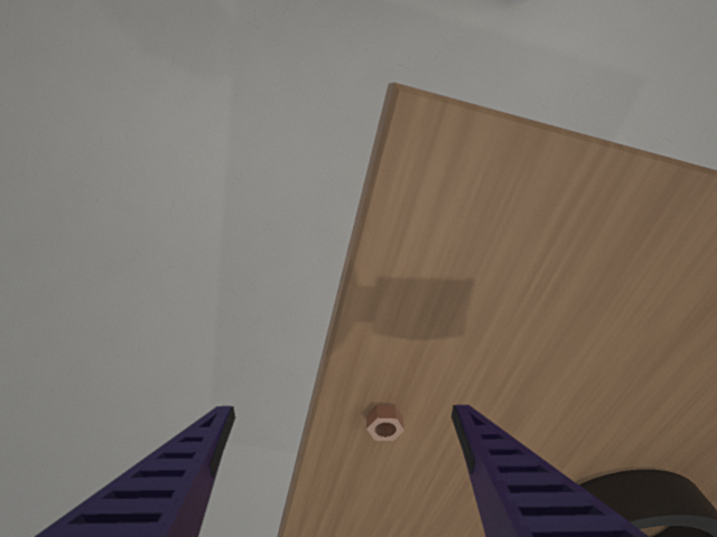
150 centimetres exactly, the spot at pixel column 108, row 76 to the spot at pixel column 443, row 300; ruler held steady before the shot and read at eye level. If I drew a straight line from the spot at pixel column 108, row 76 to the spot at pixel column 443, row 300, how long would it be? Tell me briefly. Straight line: 150 centimetres.
